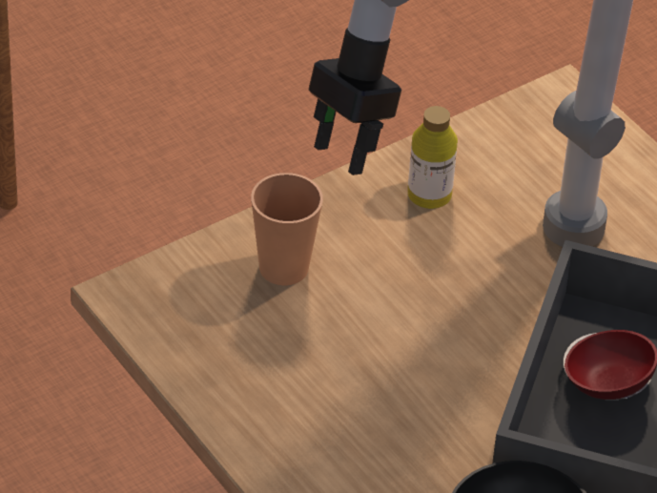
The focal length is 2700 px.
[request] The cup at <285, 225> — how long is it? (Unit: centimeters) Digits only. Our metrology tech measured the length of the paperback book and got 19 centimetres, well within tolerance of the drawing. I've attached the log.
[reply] 13
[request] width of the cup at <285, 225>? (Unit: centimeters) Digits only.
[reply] 7
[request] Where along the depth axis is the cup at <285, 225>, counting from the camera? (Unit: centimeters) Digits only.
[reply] 296
